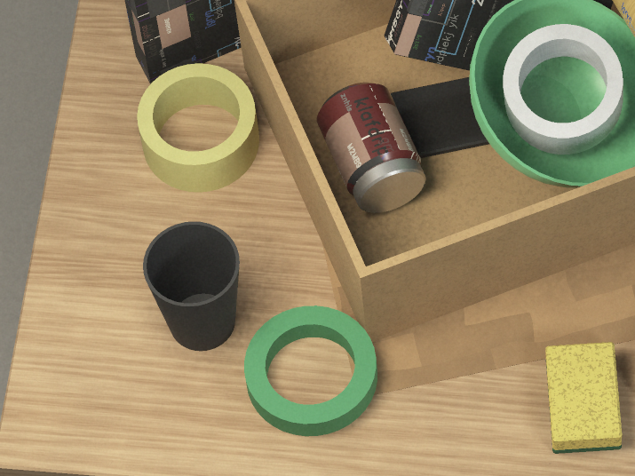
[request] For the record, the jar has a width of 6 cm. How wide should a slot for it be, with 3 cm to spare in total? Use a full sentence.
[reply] That comes to 9 cm.
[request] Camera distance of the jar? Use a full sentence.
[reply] The camera sees the jar at a depth of 281 cm.
